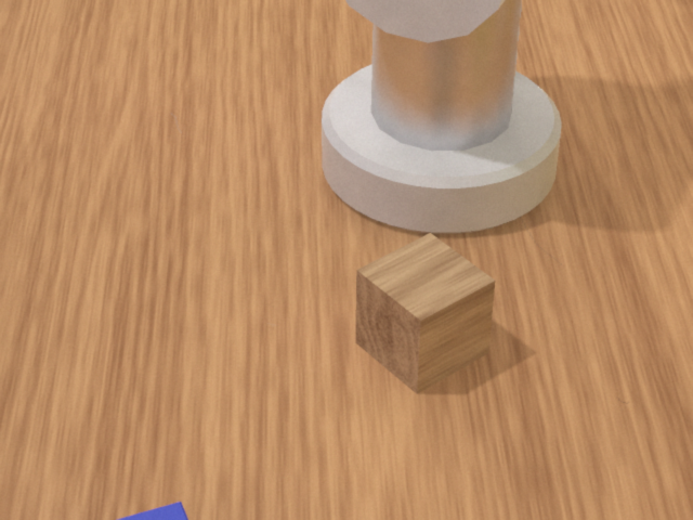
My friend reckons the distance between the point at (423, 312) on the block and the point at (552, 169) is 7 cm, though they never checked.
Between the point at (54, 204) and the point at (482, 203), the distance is 22 cm.
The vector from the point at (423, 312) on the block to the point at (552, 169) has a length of 16 cm.
